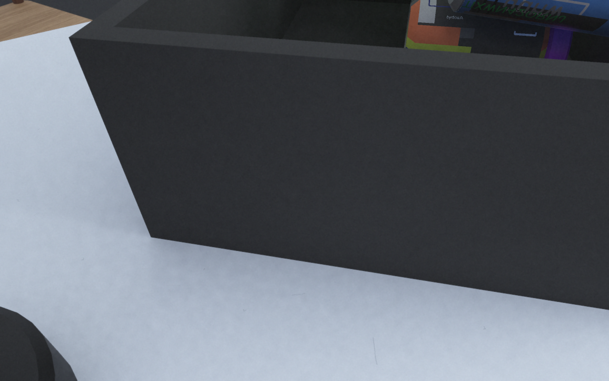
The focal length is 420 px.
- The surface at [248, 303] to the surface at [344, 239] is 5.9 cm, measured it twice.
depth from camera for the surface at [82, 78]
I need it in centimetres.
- approx. 39.1 cm
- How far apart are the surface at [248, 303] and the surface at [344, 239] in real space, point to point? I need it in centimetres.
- 5.9 cm
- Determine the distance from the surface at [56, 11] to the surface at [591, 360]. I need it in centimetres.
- approx. 141.5 cm
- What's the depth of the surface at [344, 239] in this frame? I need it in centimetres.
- approx. 21.5 cm
